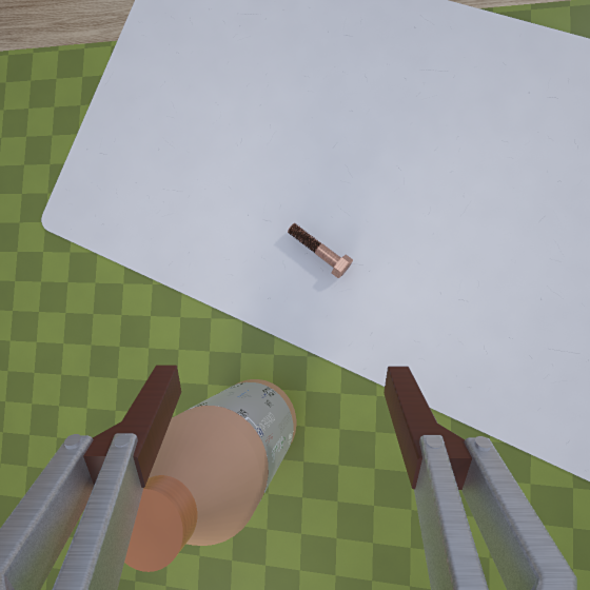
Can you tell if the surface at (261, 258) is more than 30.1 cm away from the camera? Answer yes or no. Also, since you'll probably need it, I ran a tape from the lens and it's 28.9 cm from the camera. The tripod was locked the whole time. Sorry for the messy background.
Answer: No
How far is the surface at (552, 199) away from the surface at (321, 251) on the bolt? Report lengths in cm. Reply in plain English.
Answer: 15.8 cm
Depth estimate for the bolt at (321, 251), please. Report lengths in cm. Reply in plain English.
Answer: Depth: 27 cm.
